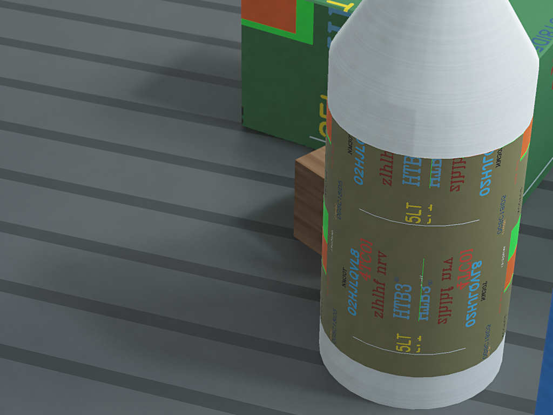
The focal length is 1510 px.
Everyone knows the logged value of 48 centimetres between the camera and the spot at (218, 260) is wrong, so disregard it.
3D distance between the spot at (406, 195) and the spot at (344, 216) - 2.9 centimetres
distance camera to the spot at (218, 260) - 60.2 centimetres
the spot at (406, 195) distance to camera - 48.1 centimetres
